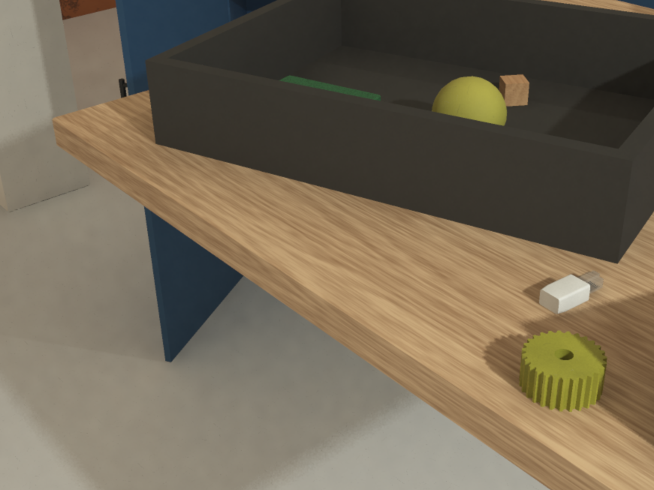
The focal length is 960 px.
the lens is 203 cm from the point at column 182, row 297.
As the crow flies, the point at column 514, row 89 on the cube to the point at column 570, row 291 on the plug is 32 cm.
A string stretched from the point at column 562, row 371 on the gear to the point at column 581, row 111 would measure 40 cm.
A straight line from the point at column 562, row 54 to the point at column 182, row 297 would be 128 cm long.
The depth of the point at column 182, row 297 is 203 cm.
